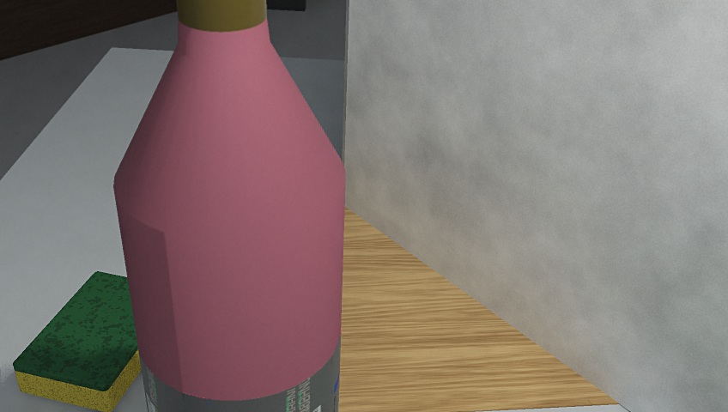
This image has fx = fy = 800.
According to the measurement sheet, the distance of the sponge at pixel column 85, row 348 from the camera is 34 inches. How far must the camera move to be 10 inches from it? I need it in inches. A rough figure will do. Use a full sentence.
That comes to 24 inches.
